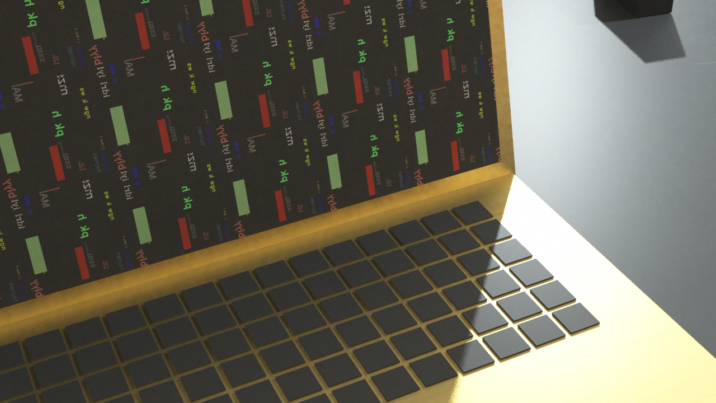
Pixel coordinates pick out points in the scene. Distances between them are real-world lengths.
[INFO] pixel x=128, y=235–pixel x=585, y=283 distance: 22.4 centimetres
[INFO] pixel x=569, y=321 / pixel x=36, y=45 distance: 27.3 centimetres
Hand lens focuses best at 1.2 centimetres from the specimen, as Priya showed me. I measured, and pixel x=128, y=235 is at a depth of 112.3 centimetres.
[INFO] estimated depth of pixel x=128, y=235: 112.3 centimetres
